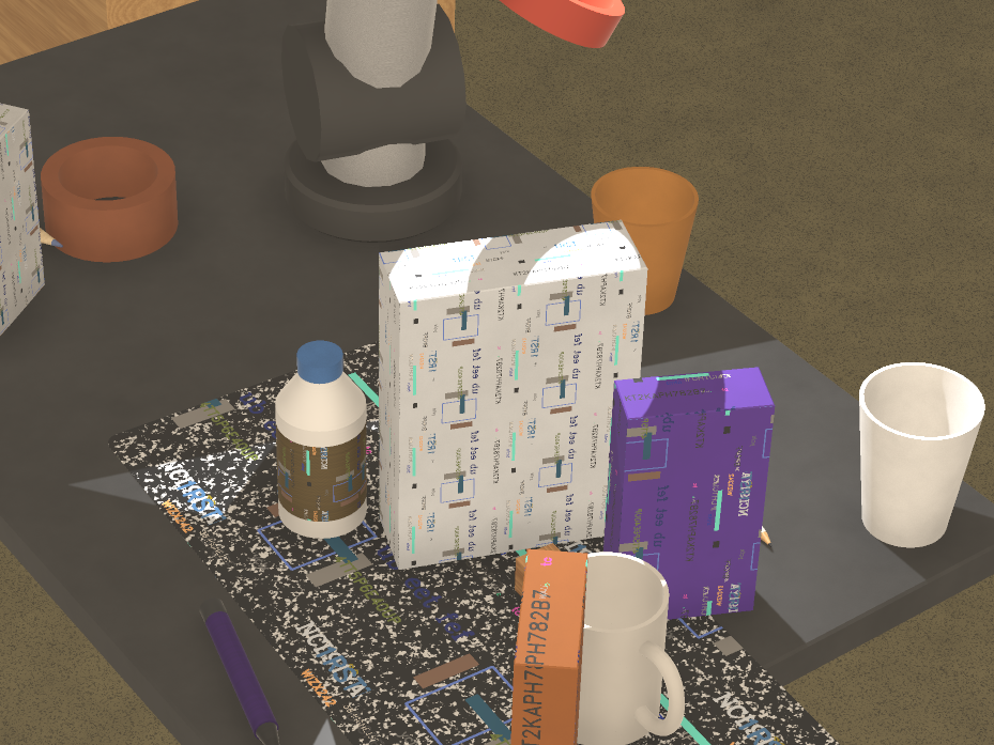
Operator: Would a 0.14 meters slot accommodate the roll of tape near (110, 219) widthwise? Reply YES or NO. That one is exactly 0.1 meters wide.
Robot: YES.
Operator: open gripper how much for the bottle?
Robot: About 0.06 meters.
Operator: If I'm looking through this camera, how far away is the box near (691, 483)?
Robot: About 1.75 meters.
